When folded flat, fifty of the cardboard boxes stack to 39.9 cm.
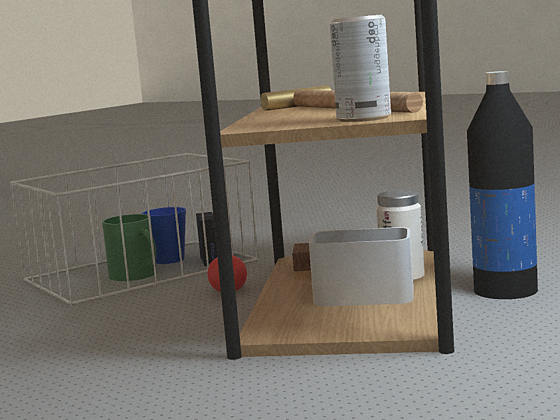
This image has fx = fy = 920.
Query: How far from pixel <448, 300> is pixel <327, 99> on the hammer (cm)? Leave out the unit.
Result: 36.2
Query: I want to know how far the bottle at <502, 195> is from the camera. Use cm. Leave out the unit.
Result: 126.3
